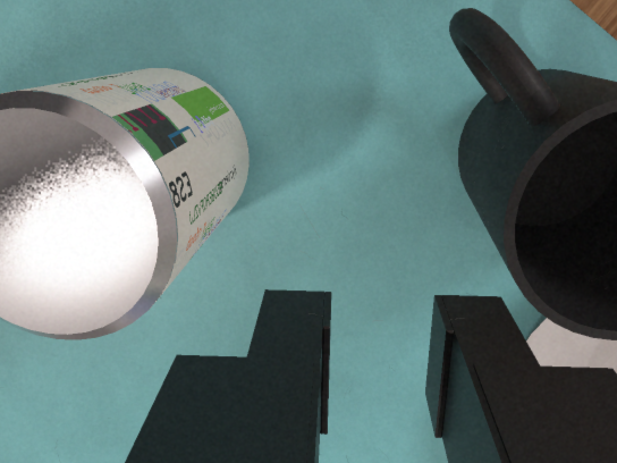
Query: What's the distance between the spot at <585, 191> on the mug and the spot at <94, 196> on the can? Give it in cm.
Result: 20 cm.
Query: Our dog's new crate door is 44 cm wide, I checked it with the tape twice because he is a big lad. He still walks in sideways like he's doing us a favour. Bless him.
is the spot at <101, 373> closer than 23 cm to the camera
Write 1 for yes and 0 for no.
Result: 0
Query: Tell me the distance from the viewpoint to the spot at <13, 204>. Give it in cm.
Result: 17 cm.
